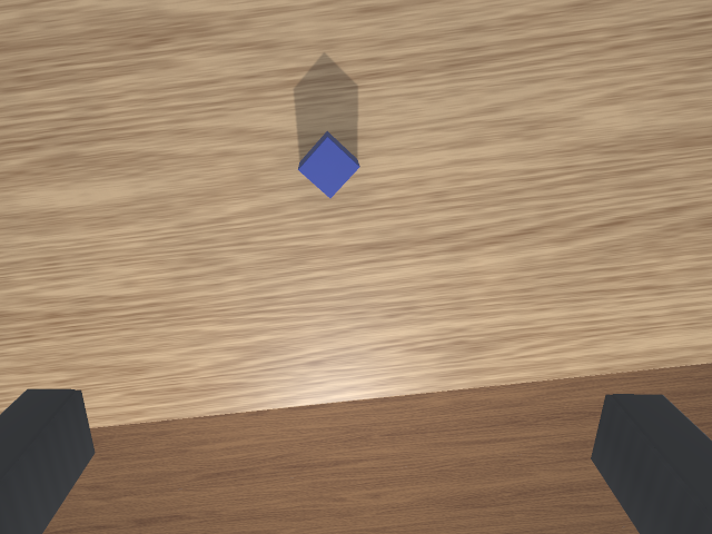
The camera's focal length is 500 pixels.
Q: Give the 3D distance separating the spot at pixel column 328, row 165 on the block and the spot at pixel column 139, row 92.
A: Approximately 149 mm.
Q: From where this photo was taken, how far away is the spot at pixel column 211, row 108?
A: Roughly 362 mm from the viewpoint.
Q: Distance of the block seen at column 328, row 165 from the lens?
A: 352 mm or so.
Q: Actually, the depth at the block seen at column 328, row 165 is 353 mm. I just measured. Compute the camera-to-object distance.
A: The answer is 353 mm.
